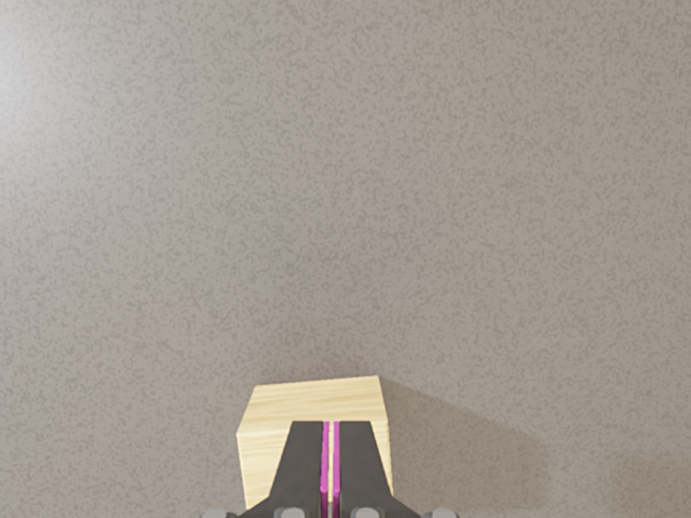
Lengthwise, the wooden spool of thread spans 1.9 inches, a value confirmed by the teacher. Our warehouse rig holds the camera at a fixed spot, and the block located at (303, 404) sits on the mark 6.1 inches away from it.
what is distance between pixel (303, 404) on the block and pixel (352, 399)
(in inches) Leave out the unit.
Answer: 0.7
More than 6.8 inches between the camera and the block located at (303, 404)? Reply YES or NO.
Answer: NO
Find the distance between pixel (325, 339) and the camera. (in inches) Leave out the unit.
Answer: 6.7
